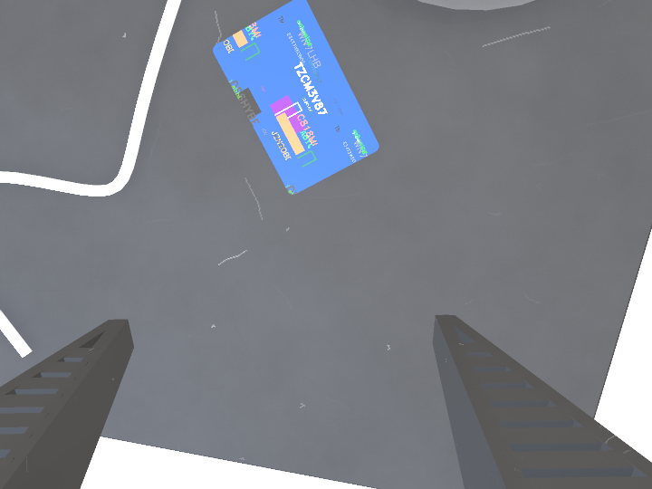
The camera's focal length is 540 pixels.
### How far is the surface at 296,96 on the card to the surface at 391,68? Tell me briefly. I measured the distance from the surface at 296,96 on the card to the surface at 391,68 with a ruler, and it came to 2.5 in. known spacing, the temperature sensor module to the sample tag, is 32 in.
2.5 in

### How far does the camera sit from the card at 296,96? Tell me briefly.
13.9 in.

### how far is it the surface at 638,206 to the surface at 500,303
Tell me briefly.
Straight line: 4.3 in.

